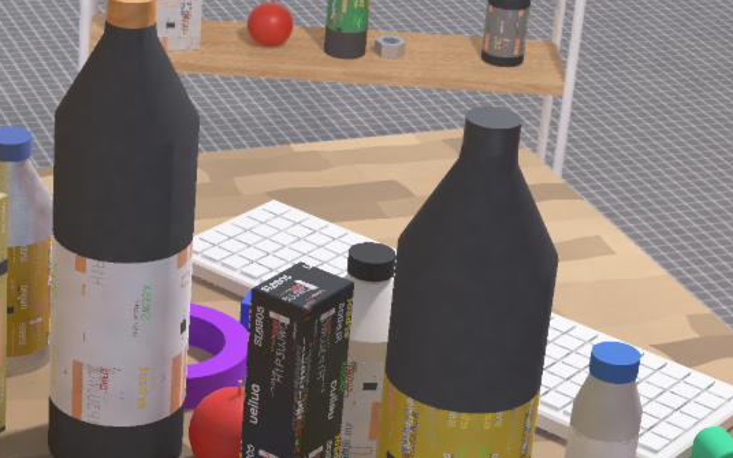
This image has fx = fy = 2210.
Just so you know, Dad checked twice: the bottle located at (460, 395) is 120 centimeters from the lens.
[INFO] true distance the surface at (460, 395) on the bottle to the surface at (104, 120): 27.5 centimeters
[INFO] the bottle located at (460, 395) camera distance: 120 centimeters
